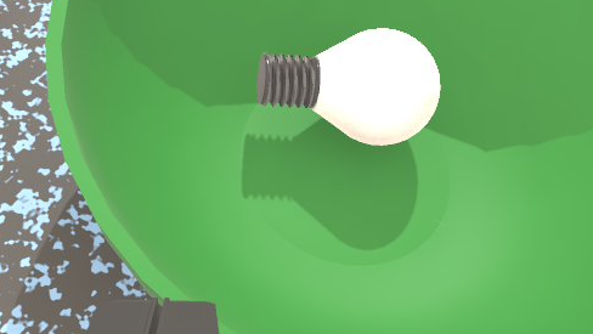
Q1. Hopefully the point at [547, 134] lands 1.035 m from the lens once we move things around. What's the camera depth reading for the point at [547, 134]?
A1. 0.201 m

